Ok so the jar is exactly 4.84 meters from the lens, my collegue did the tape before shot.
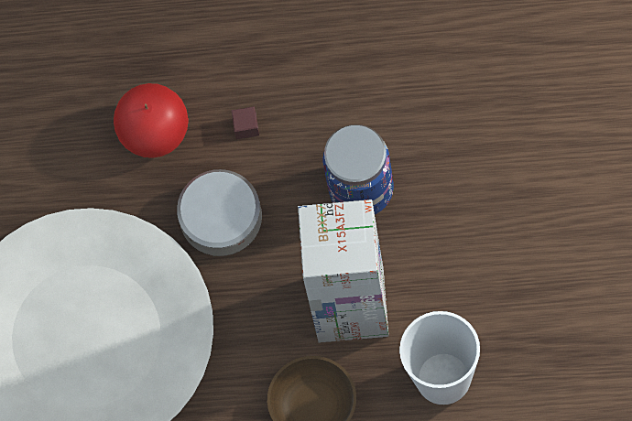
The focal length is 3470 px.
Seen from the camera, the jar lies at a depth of 4.84 meters.
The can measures 0.12 meters across.
